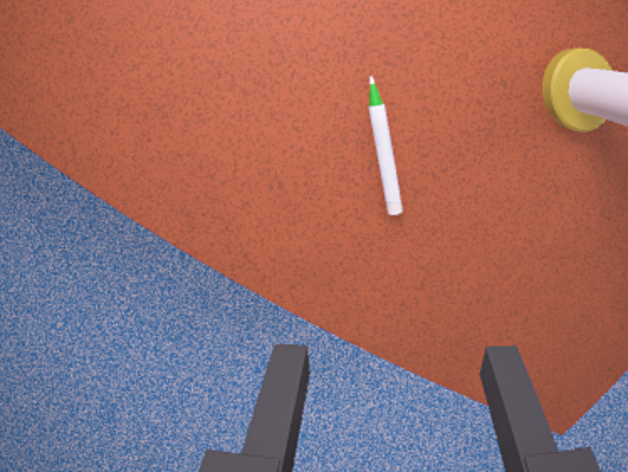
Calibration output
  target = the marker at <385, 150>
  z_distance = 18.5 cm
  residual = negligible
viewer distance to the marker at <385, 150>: 18.5 cm
